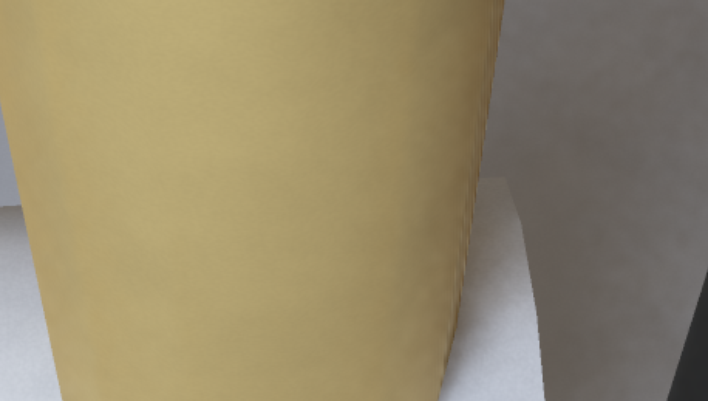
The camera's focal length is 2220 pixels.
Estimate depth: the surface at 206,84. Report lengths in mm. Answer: 298 mm
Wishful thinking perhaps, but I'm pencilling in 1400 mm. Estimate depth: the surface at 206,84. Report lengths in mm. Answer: 298 mm
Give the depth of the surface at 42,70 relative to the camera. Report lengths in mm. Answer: 312 mm
